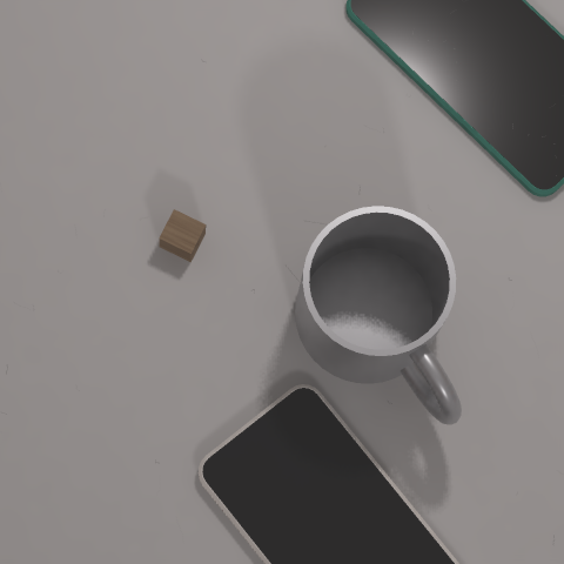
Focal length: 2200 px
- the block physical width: 0.8 inches
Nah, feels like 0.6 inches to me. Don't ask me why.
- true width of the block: 0.8 inches
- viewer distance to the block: 42.7 inches
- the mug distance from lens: 43.1 inches
